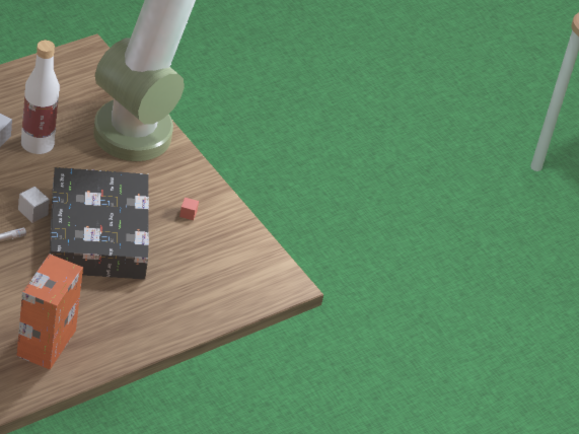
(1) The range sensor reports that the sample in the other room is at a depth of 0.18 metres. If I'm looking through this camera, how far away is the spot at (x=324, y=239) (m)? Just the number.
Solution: 4.96
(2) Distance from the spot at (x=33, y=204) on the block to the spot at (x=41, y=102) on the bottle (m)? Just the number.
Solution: 0.19
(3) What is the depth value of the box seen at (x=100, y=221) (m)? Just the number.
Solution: 3.72
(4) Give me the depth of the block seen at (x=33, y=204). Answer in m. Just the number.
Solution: 3.75
